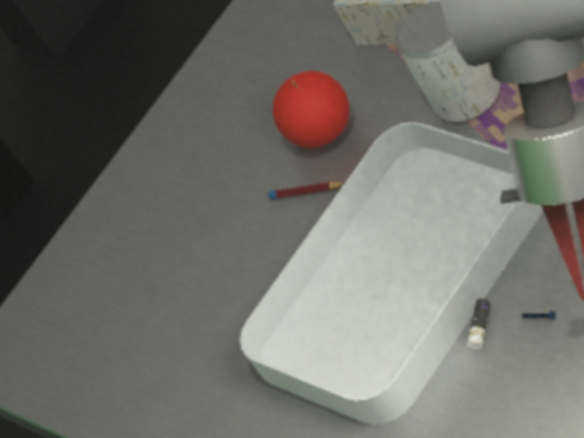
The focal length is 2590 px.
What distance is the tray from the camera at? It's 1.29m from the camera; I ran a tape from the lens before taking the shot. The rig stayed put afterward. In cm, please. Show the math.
Distance = 129.0 cm (your figure)
There's nothing to calculate: the depth is 129.0 cm.
